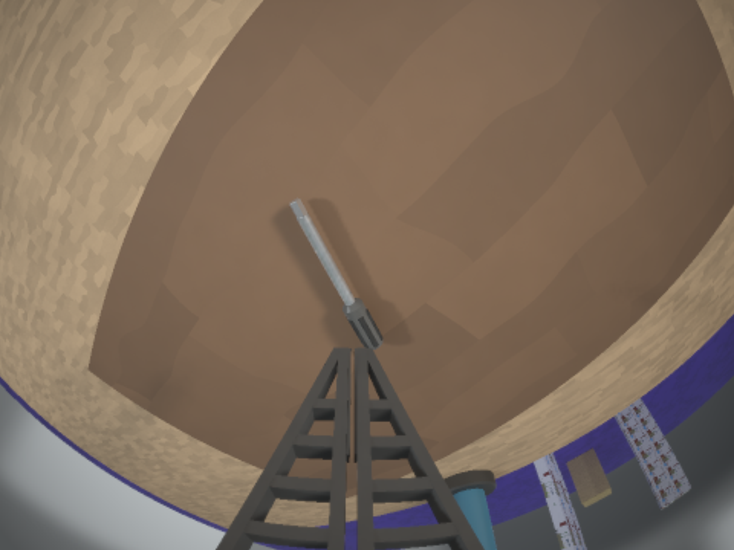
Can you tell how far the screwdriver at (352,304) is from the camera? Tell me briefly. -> Somewhere near 21.2 centimeters.
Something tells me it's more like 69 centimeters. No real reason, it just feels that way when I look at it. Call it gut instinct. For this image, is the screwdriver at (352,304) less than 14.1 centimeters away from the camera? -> No.
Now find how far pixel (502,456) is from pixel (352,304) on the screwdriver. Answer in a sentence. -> They're about 33.5 centimeters apart.
